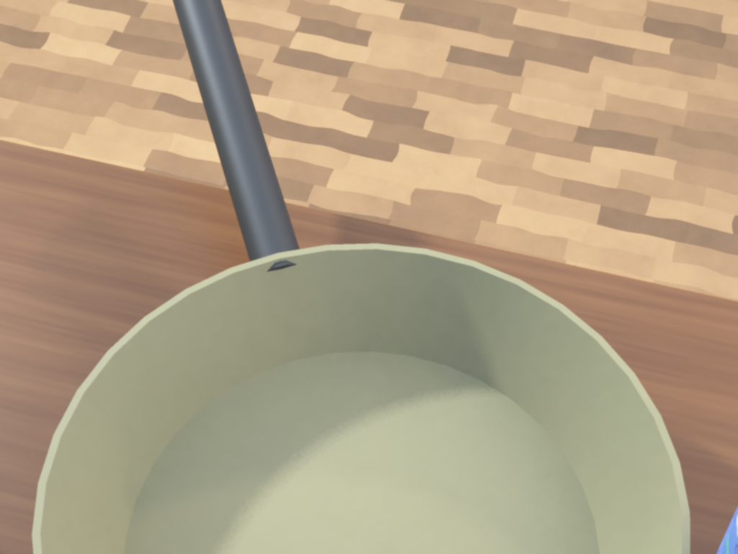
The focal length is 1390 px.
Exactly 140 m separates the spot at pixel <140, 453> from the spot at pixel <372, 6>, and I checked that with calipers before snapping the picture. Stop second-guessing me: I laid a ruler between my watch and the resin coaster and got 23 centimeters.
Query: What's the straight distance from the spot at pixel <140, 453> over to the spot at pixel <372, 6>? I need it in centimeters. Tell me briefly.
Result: It looks closer to 135.3 centimeters, so I'd double-check that 140 m.
